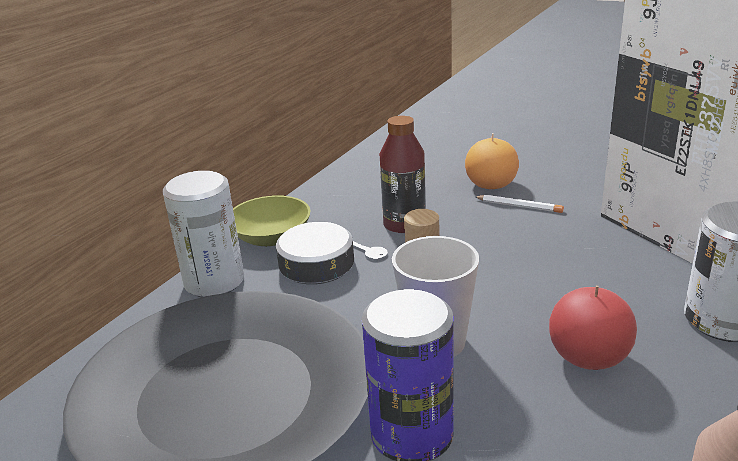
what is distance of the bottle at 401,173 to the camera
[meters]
~0.822 meters
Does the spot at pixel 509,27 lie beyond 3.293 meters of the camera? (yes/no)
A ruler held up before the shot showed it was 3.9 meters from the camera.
Yes
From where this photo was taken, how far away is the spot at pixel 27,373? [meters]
~0.986 meters
